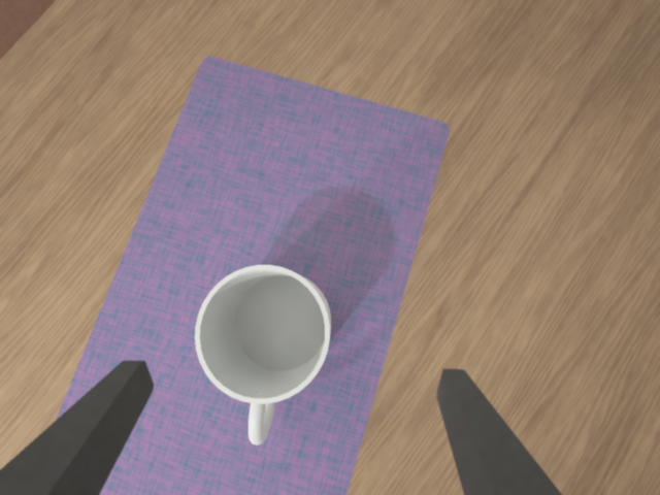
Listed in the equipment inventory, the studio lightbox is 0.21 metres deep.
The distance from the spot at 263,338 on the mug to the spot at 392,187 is 0.18 metres.
